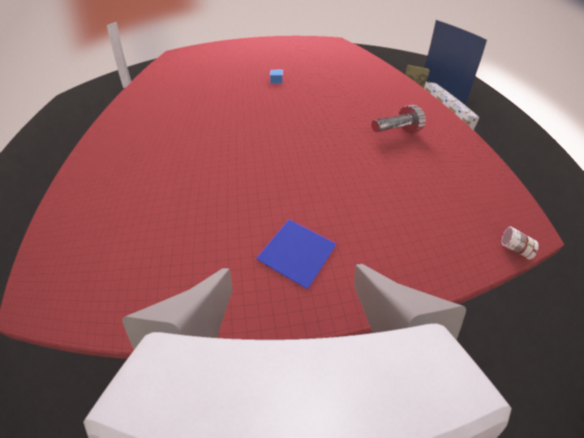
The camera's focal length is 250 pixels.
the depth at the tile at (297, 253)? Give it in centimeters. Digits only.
22.6

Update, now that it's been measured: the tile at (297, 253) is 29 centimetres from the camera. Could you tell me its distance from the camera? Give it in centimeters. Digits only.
29

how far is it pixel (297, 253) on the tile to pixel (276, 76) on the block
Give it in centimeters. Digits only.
55.1

